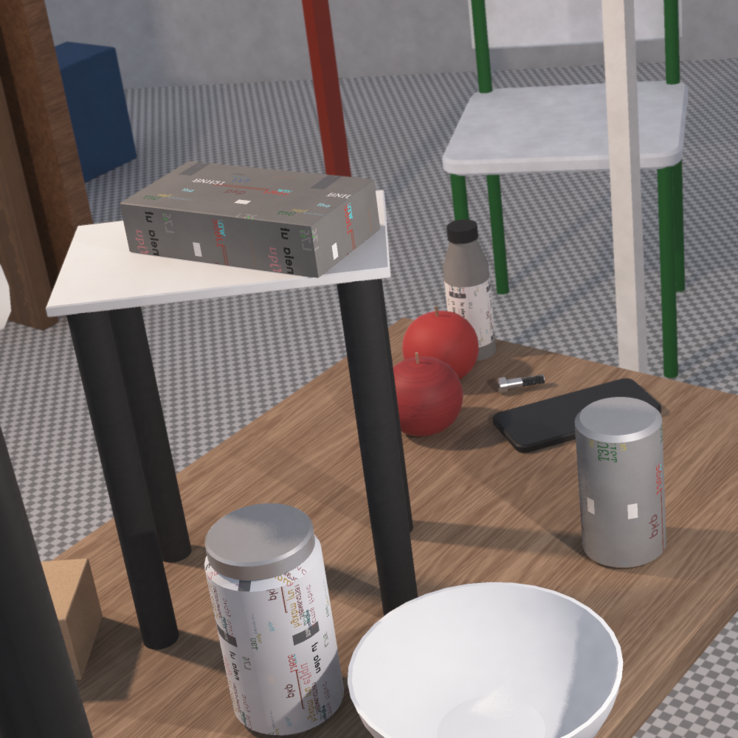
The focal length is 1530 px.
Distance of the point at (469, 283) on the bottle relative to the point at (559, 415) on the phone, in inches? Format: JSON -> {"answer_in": 6.8}
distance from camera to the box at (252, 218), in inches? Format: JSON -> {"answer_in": 40.7}
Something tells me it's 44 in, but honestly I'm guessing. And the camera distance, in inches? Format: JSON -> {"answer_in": 40.7}
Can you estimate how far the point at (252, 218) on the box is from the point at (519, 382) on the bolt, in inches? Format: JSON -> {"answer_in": 19.5}
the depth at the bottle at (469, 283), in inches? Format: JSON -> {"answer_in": 58.8}
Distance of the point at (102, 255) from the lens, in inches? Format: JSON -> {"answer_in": 43.7}
